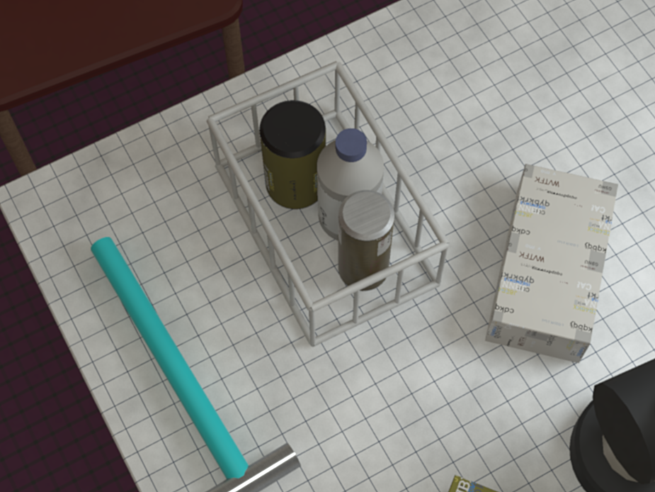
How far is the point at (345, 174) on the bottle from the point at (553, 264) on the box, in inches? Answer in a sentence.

The Euclidean distance from the point at (345, 174) on the bottle to the point at (553, 264) on the box measures 9 inches.

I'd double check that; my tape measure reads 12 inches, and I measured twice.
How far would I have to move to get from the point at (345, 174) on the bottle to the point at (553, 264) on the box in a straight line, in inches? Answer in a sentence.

The distance from the point at (345, 174) on the bottle to the point at (553, 264) on the box is 12 inches.

